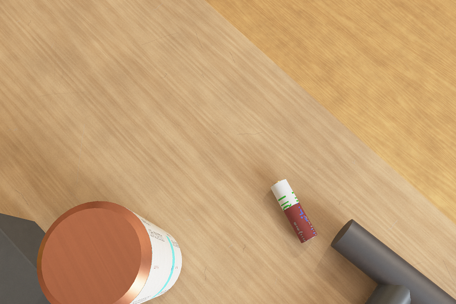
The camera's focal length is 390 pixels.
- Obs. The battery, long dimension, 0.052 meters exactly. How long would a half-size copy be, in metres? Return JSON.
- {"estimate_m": 0.026}
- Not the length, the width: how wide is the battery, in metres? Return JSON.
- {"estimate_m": 0.014}
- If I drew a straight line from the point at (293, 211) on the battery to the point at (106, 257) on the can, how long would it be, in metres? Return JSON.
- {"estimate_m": 0.17}
